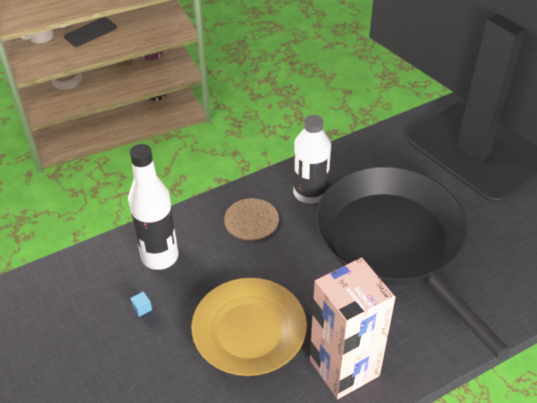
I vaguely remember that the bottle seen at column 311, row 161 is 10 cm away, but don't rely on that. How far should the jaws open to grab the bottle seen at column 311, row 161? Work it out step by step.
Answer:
Distance ≈ 123.5 cm
Endpoints: (294, 158), (329, 159)
Apparent span = √((329 − 294)² + (159 − 158)²) = 35 px
Focal length ≈ 760 px
Actual span = distance × apparent span / focal length = 123.5 × 35 / 760 = 5.7 cm
